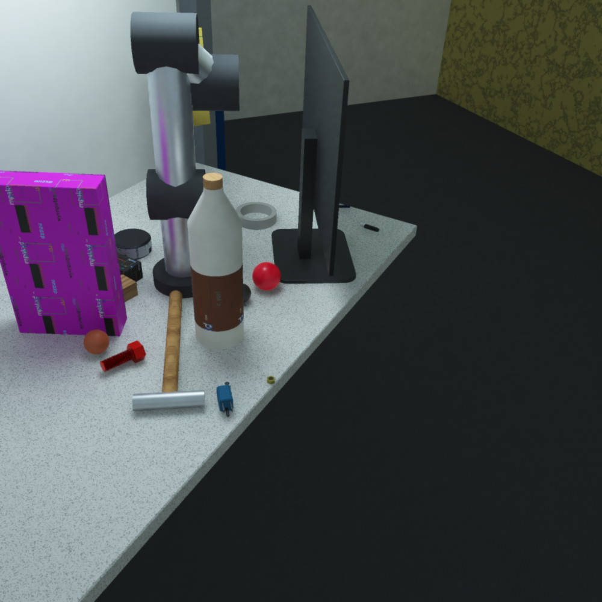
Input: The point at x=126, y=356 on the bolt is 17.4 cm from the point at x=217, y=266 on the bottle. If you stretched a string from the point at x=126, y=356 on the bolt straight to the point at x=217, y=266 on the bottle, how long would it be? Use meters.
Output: It comes to 0.174 m.
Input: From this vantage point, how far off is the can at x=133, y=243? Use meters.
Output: That's 1.048 m.
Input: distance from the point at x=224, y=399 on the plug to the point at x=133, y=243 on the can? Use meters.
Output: Straight line: 0.4 m.
